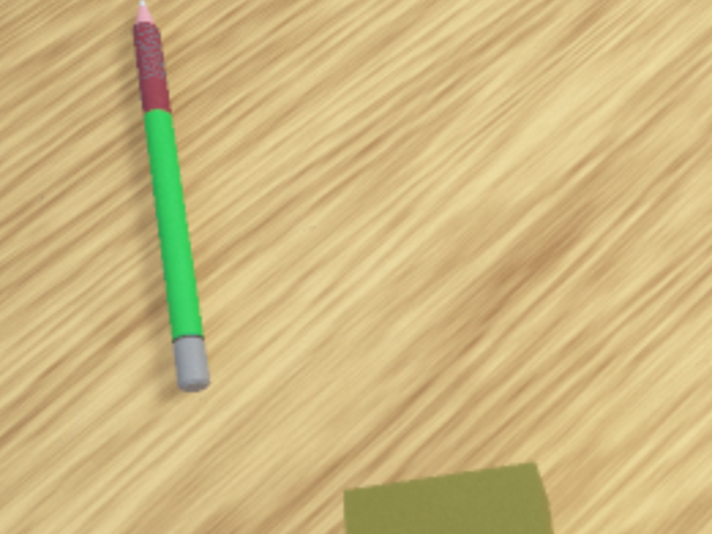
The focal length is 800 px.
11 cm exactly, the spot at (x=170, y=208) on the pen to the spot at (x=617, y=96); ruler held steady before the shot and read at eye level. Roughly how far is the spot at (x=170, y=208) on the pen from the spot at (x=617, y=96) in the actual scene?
I'll go with the given 11 cm.
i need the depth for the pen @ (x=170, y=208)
20.2 cm from the camera.
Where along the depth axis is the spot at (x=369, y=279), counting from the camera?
Depth: 18.8 cm.
